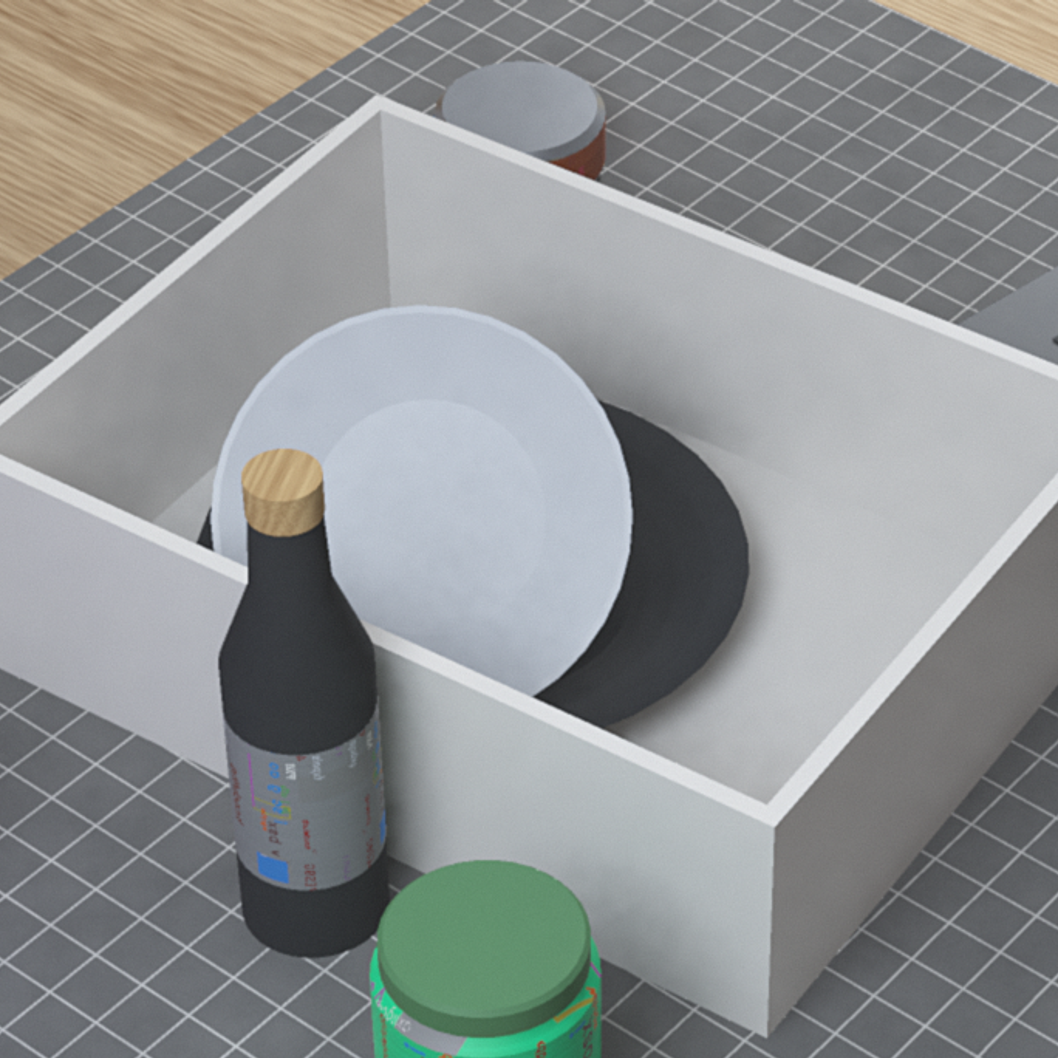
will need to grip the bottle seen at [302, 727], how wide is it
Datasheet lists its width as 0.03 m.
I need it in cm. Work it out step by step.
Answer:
Actual span ≈ 3.0 cm (as stated)
No estimate is needed, so the answer is 3.0 cm.
